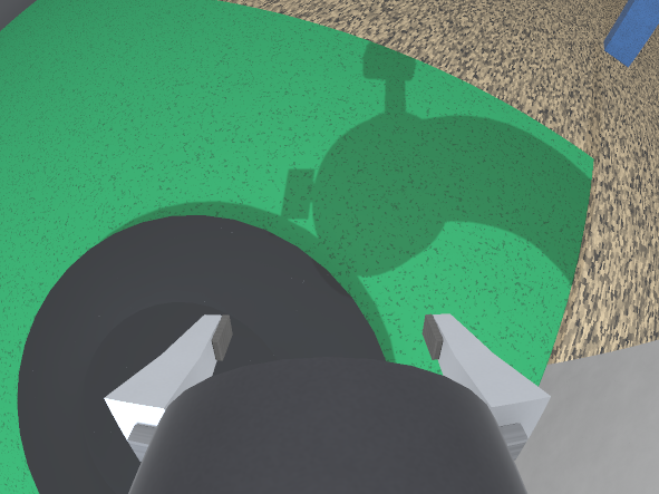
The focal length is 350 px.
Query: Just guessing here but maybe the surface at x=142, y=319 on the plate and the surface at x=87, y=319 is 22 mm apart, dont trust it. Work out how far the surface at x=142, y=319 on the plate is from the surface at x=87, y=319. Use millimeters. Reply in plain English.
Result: A straight line from the surface at x=142, y=319 on the plate to the surface at x=87, y=319 would be 40 mm long.
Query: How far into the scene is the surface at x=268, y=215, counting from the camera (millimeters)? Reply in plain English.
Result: The z-distance from the camera to the surface at x=268, y=215 is 222 mm.
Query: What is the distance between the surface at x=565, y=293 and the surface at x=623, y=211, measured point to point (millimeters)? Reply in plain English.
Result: A string stretched from the surface at x=565, y=293 to the surface at x=623, y=211 would measure 1303 mm.
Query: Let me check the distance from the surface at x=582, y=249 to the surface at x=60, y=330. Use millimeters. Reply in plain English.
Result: From the surface at x=582, y=249 to the surface at x=60, y=330 it is 1294 mm.
